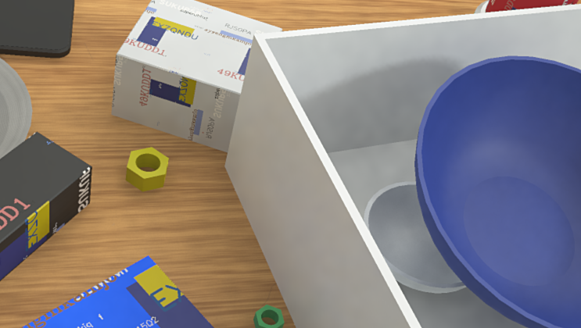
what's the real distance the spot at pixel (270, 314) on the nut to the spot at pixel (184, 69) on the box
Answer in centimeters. 17.5 centimeters
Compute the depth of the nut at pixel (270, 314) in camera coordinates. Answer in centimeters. 53.5 centimeters
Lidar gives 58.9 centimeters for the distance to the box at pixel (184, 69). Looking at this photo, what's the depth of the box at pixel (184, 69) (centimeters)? 58.9 centimeters
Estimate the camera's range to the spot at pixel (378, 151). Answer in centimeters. 65.4 centimeters
